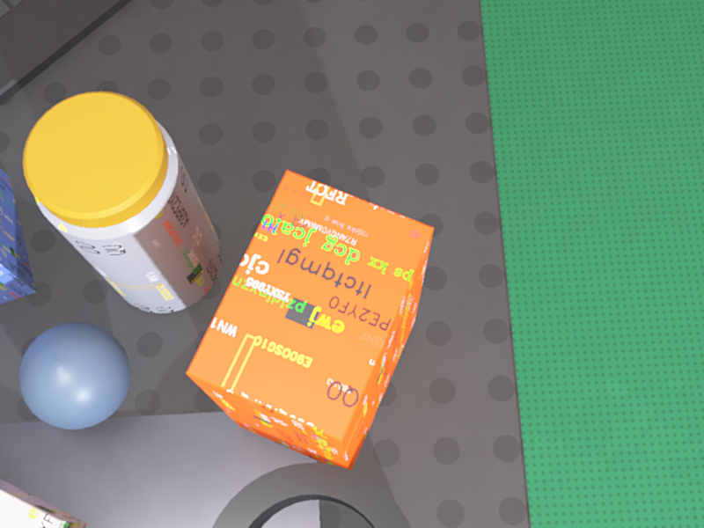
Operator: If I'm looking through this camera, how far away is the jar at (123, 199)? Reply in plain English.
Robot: The z-distance from the camera to the jar at (123, 199) is 0.37 m.
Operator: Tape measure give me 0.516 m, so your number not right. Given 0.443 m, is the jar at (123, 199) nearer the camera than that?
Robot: Nope
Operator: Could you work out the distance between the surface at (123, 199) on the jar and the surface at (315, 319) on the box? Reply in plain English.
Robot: As the crow flies, the surface at (123, 199) on the jar to the surface at (315, 319) on the box is 0.138 m.
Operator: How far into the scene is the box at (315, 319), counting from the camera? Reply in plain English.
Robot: The z-distance from the camera to the box at (315, 319) is 0.482 m.
